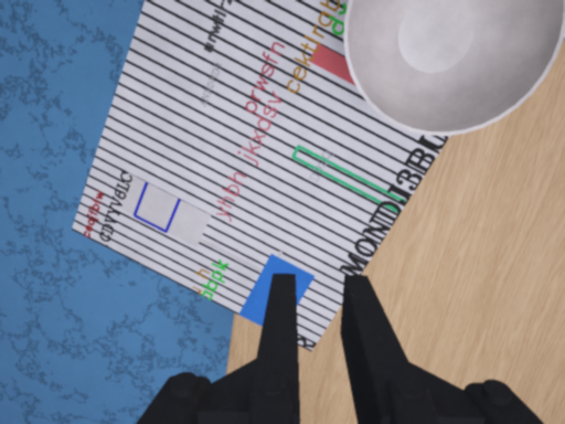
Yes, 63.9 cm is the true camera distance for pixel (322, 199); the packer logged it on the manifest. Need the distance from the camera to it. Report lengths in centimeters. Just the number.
63.9
